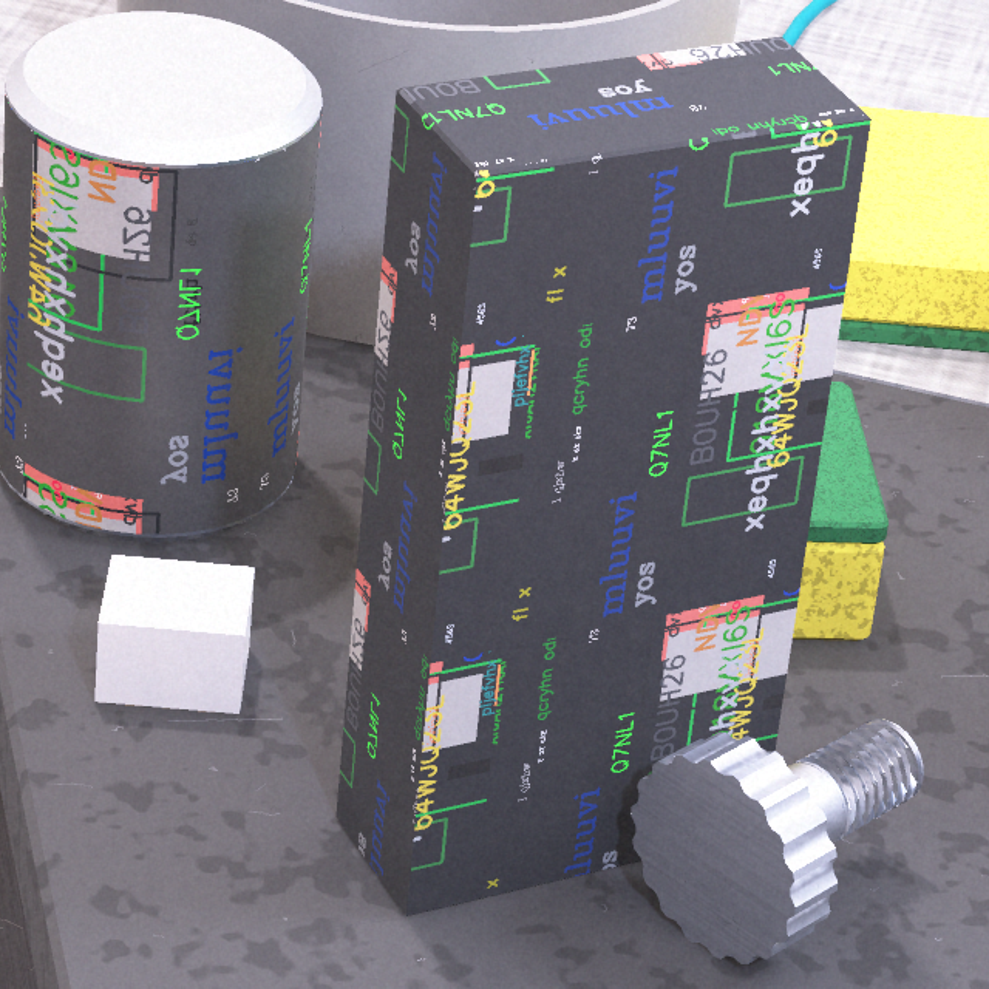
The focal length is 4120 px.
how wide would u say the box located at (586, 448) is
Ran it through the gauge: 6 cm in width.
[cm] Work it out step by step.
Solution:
Physical span = 6.0 cm (your figure)
No estimate is needed, so the answer is 6.0 cm.
